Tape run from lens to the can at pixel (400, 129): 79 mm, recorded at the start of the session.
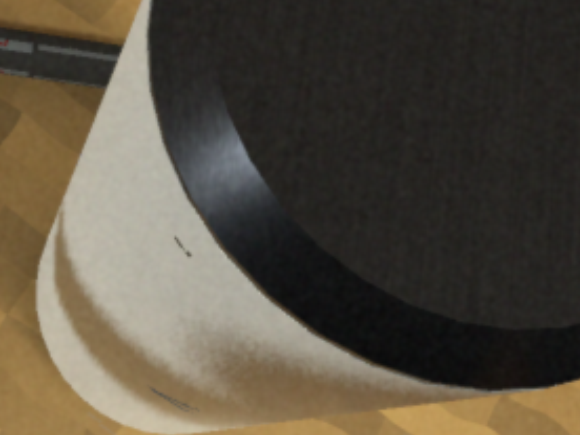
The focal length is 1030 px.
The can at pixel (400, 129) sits 79 mm from the camera.
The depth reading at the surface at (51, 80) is 206 mm.
